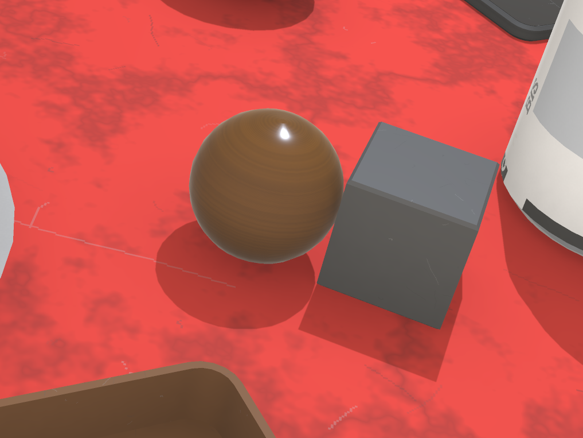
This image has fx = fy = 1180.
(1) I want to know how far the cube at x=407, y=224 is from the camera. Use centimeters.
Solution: 36.5
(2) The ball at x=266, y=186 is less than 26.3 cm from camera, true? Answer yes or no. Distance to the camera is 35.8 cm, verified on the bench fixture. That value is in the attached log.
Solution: No.
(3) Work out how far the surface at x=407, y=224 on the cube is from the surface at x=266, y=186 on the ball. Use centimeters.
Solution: 4.6
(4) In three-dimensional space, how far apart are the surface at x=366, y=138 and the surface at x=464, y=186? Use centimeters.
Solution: 10
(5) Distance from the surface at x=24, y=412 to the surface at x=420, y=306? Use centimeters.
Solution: 14
